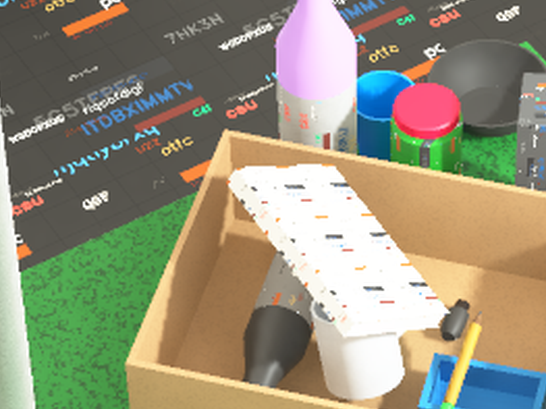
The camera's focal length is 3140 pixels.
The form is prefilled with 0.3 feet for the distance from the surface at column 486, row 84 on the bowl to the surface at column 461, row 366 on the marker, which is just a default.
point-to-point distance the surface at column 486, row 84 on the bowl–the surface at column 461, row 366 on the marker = 1.4 feet
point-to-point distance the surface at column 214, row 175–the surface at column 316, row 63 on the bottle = 0.5 feet
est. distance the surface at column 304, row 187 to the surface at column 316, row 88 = 0.4 feet
